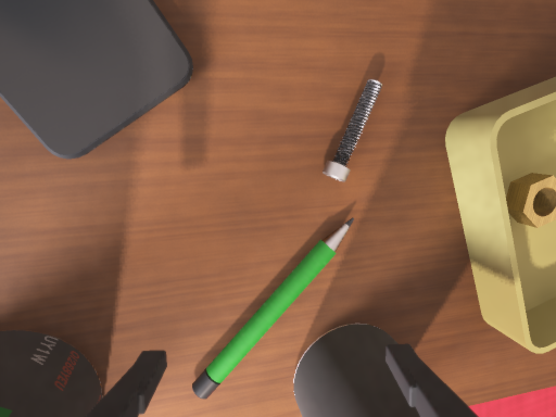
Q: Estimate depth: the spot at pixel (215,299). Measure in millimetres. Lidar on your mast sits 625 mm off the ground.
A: 189 mm
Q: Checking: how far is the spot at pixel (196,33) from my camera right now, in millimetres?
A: 162 mm
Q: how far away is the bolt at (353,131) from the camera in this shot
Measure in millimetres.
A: 179 mm
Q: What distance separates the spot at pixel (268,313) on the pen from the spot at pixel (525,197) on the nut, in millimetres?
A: 151 mm
